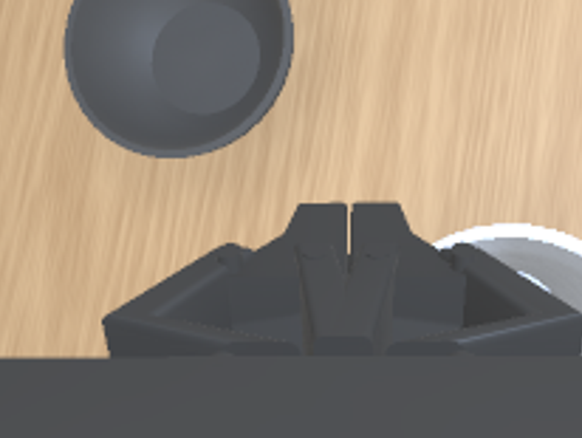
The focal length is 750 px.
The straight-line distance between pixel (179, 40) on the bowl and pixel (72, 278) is 10.8 centimetres.
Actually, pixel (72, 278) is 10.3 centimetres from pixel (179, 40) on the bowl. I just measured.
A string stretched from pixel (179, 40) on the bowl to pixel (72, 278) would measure 10.3 centimetres.
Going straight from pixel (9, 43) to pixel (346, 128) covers 14.7 centimetres.
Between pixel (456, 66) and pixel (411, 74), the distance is 1.7 centimetres.
